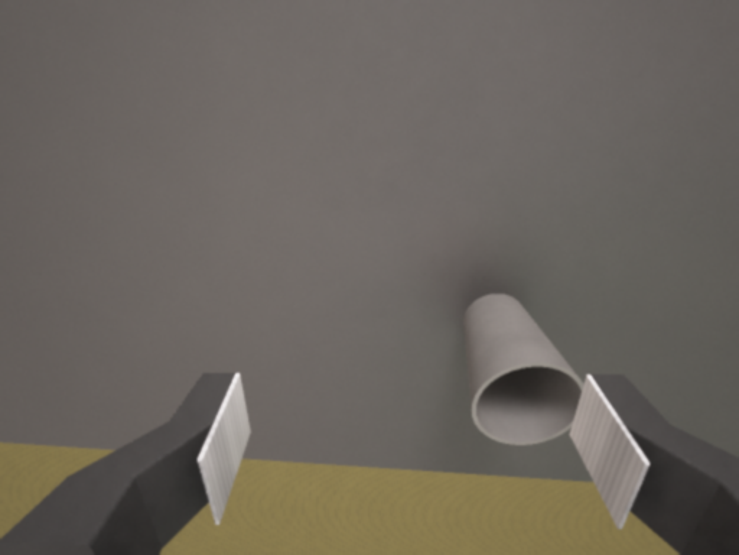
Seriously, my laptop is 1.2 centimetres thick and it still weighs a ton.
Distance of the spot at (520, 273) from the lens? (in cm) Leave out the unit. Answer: 35.8
